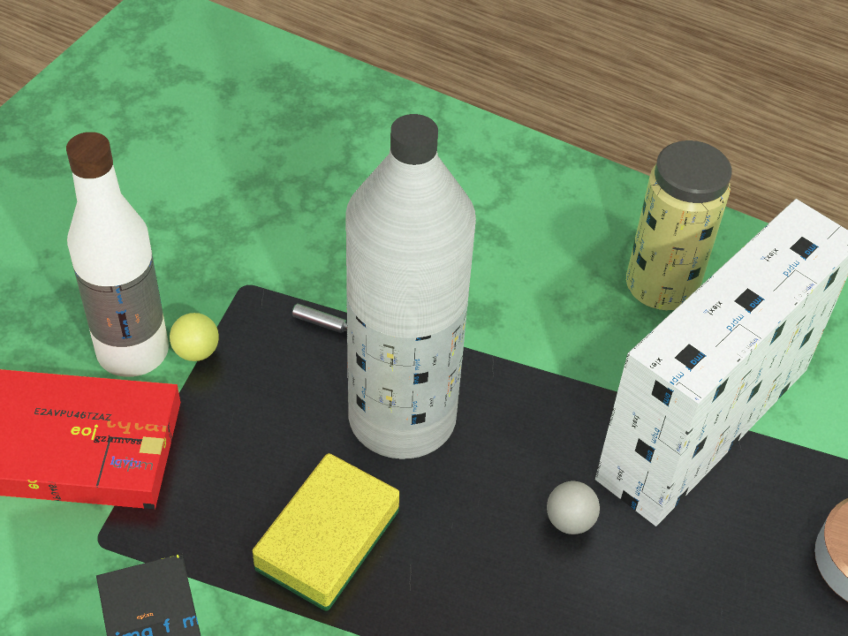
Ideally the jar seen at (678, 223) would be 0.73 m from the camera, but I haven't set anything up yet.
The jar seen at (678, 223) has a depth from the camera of 1.06 m.
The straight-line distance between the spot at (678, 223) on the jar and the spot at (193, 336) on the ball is 0.4 m.
